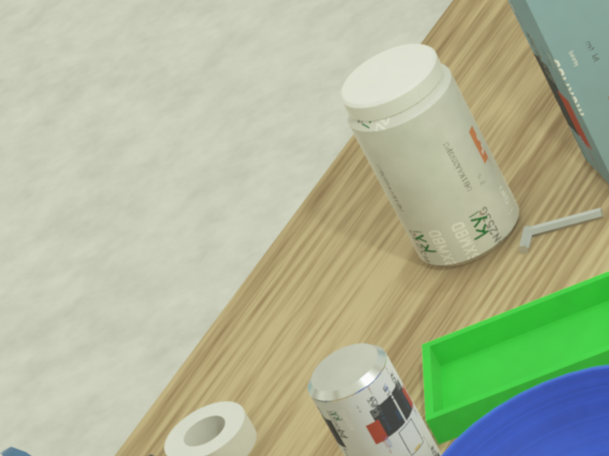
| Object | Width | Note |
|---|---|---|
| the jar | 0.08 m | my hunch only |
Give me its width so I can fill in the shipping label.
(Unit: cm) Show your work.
Depth ≈ 218.4 cm
Opposite edges: (379, 181), (479, 130)
Size in the image = sqrt((479 - 379)^2 + (181 - 130)^2) = 112 px
Focal length ≈ 3120 px
Actual size = depth * size in the image / focal length = 218.4 * 112 / 3120 = 7.8 cm
